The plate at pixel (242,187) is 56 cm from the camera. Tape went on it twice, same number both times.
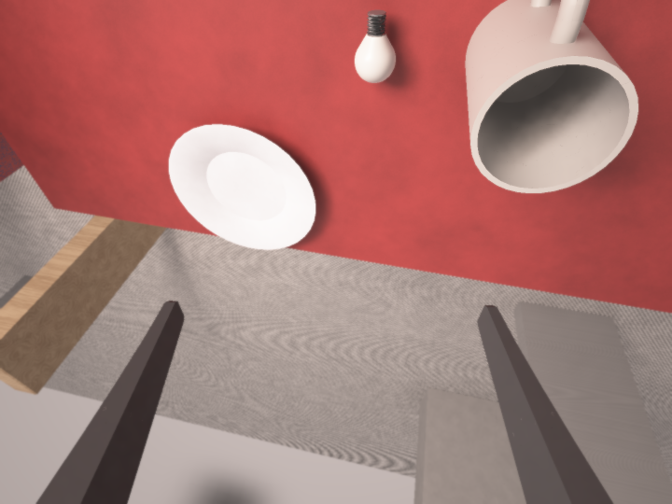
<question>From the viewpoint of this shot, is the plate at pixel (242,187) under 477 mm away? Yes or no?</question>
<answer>no</answer>
